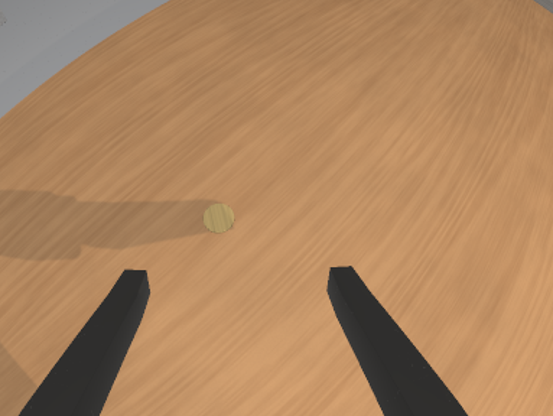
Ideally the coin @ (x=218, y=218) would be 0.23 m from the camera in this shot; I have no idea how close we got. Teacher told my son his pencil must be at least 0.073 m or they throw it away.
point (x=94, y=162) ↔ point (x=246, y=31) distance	0.18 m
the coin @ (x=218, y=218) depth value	0.201 m
